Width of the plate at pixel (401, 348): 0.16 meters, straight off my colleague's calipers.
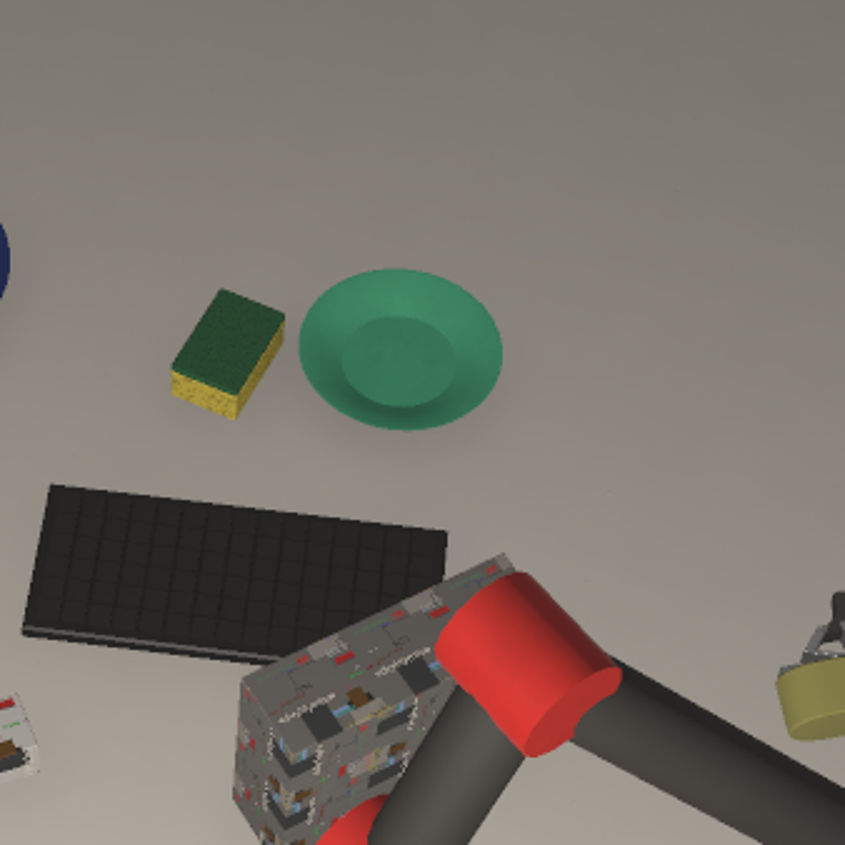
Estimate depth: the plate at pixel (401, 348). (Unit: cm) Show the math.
Actual size = 16.0 cm (your figure)
Opposite edges: (298, 348), (501, 348)
Size in pixels = 501 - 298 = 203 px
Focal length: about 2540 px
Distance = focal length * actual size / size in pixels = 2540 * 16.0 / 203 = 200.2 cm
